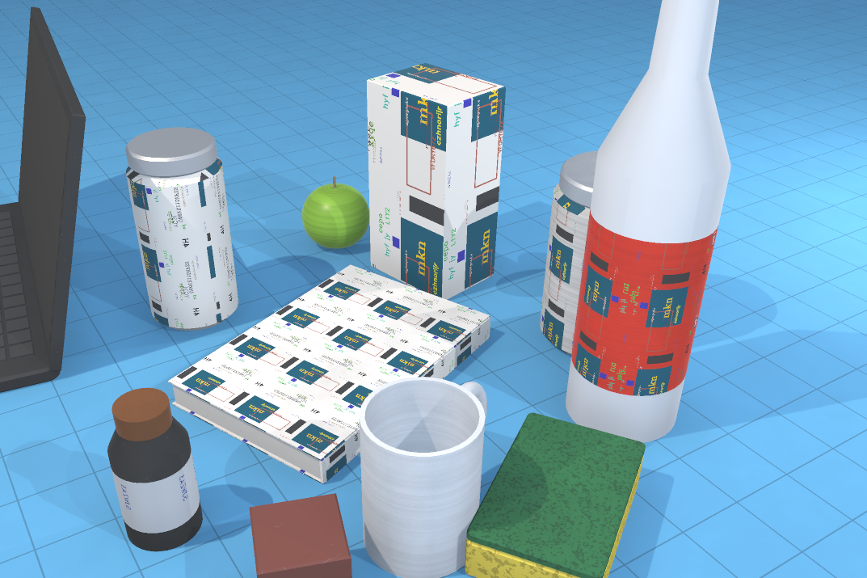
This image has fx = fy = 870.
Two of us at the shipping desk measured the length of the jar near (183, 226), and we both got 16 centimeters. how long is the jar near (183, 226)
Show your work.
Actual span ≈ 16.0 cm (from the question)
So the length is 16.0 cm.
